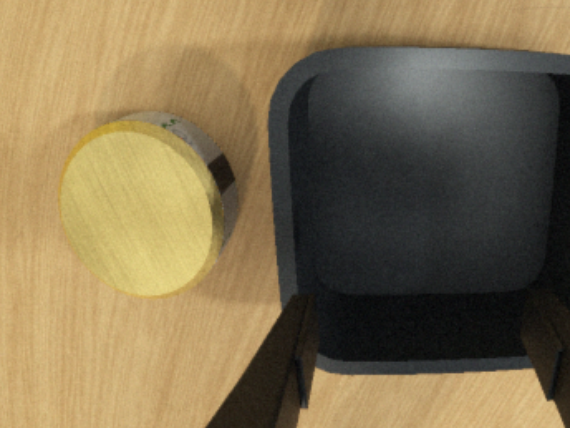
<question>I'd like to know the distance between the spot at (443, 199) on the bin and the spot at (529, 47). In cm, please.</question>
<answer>8.2cm</answer>
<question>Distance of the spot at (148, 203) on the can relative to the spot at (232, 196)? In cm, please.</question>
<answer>3.9cm</answer>
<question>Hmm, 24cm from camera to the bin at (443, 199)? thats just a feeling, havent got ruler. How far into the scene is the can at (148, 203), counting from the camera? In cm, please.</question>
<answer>22.2cm</answer>
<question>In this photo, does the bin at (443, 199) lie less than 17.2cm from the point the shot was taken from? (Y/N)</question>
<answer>N</answer>
